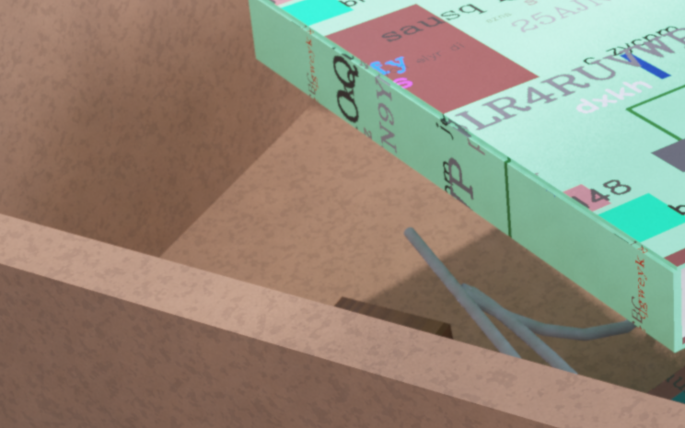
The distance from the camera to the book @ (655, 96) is 18.1 in.
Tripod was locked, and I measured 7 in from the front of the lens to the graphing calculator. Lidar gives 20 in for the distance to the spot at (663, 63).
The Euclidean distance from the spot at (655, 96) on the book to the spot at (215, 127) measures 8.8 in.
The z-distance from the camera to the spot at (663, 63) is 20 in.
